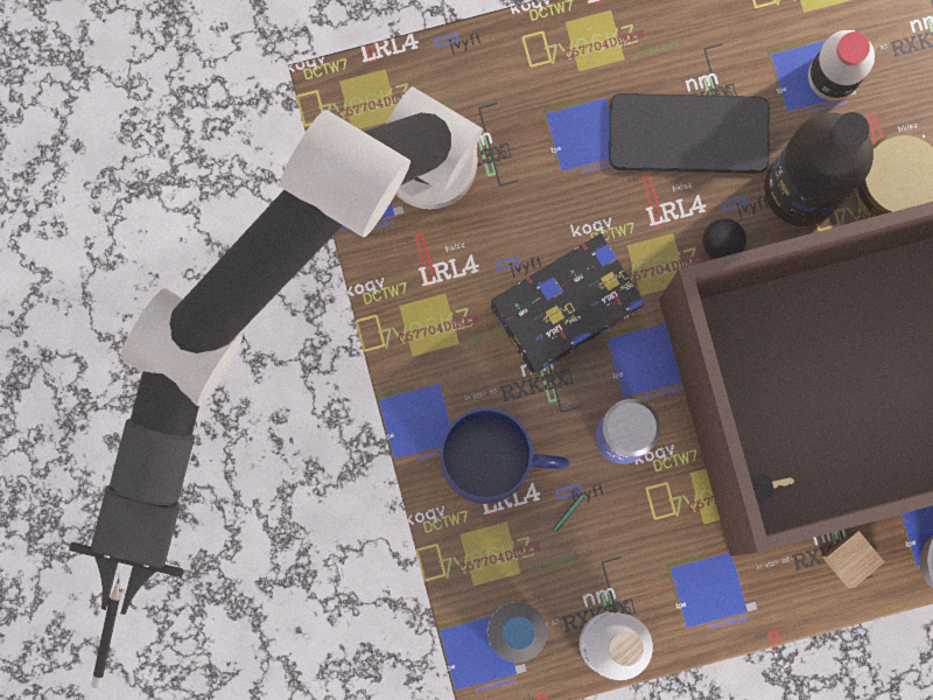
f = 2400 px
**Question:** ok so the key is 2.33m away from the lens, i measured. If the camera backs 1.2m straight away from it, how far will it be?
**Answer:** Going by the figure you gave, it's 3.53m.

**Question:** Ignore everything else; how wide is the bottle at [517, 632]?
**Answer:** 0.05m wide.

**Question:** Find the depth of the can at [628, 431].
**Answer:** The depth is 2.21m.

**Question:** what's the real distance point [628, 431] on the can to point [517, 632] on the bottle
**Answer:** I get 0.21m.

